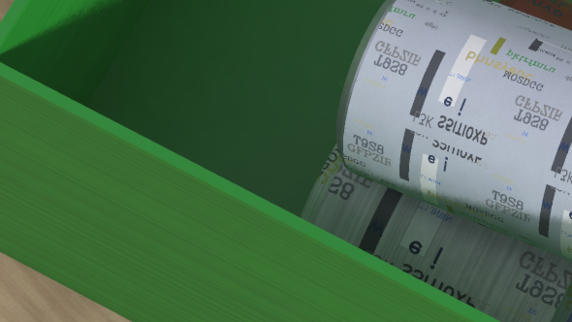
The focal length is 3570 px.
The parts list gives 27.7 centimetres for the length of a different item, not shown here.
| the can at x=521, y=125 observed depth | 120.3 centimetres |
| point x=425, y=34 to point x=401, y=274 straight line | 10.1 centimetres |
